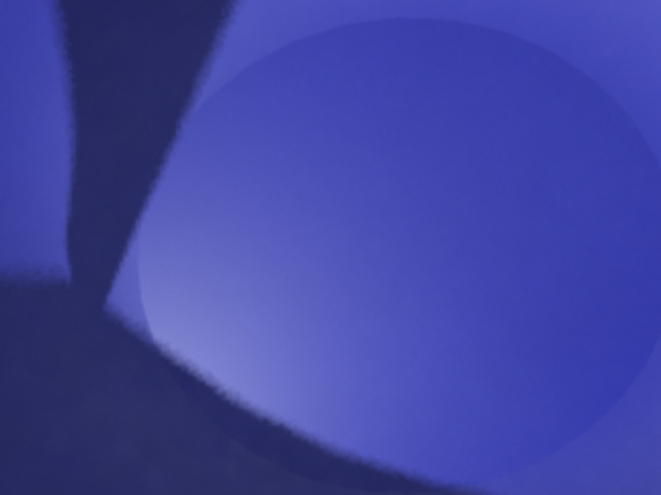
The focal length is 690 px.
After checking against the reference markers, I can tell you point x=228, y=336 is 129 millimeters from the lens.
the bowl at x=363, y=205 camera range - 116 millimeters.
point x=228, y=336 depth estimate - 129 millimeters.
